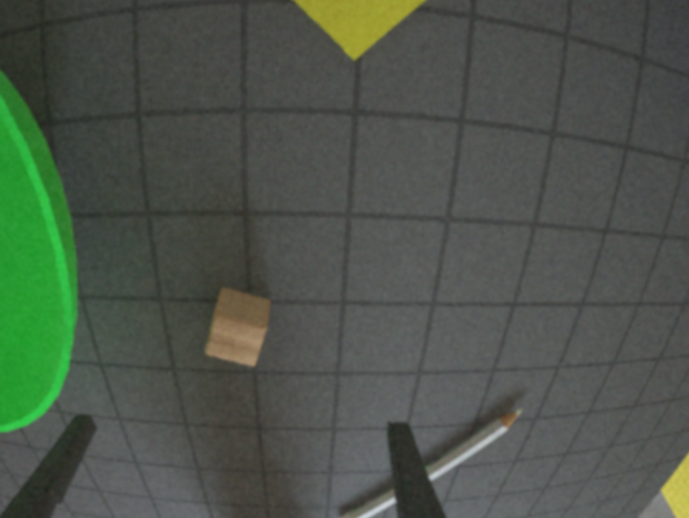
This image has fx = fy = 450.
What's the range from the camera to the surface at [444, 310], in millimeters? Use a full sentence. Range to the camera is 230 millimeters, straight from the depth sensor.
The surface at [444, 310] has a depth from the camera of 230 millimetres.
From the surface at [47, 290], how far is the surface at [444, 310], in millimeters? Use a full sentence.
From the surface at [47, 290] to the surface at [444, 310] it is 203 millimetres.
